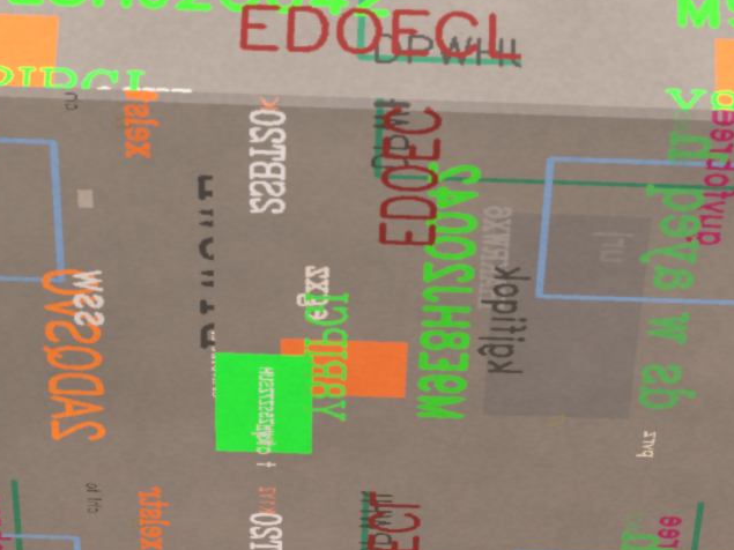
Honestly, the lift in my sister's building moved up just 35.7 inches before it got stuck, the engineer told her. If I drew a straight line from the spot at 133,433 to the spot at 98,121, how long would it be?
About 2.3 inches apart.
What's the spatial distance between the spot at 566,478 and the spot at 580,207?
They're about 2.1 inches apart.
